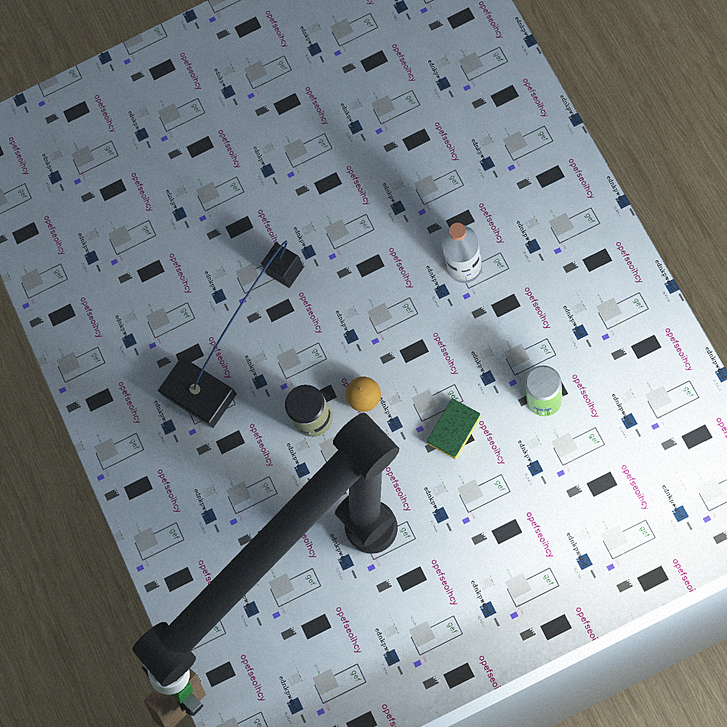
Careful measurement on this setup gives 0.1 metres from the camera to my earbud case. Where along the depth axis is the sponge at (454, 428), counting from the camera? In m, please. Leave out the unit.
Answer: 3.2
